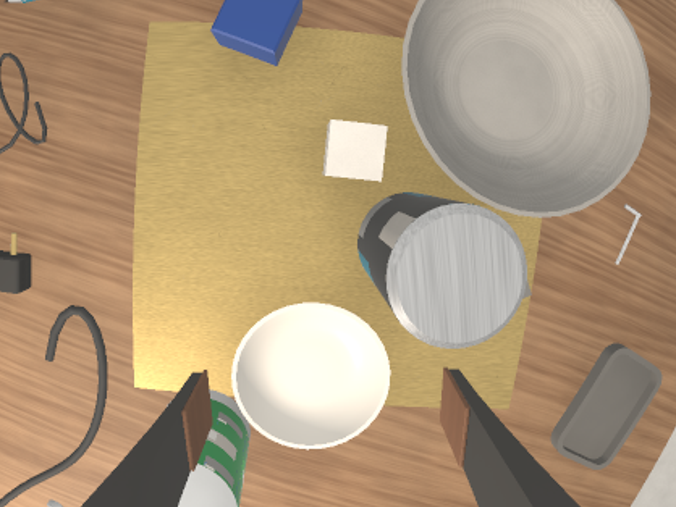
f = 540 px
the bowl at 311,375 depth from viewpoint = 354 mm
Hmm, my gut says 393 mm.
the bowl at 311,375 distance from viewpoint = 354 mm
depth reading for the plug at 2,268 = 309 mm
